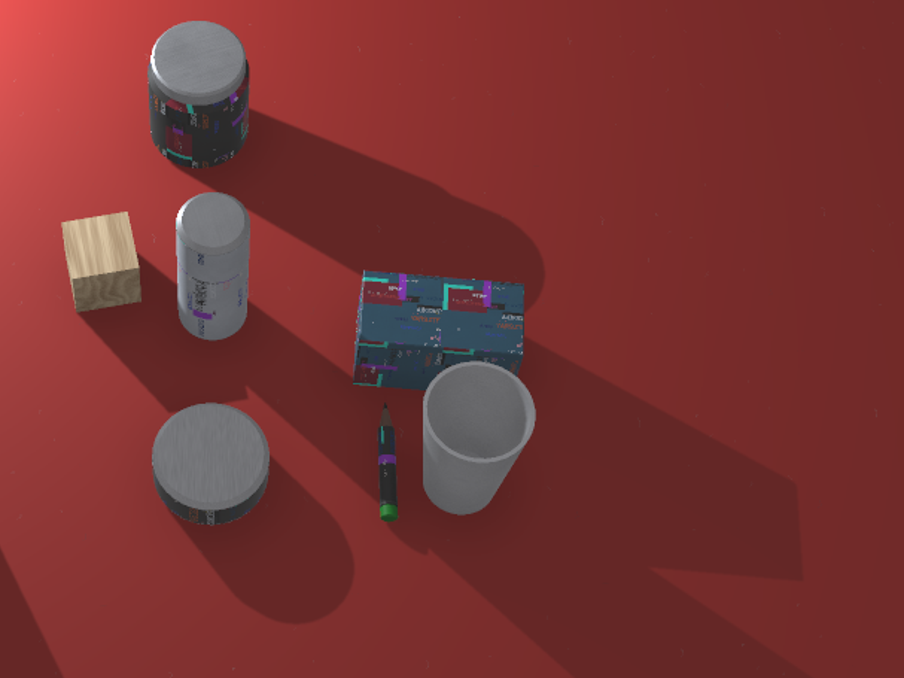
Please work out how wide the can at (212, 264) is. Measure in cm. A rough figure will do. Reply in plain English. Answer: That'd be about 5 centimeters.
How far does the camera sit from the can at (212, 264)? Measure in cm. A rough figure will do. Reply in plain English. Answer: About 132 centimeters.
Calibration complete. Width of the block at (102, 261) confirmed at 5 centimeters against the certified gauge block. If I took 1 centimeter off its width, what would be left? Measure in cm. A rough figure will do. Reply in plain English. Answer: Going by the figure you gave, it's 4 centimeters.
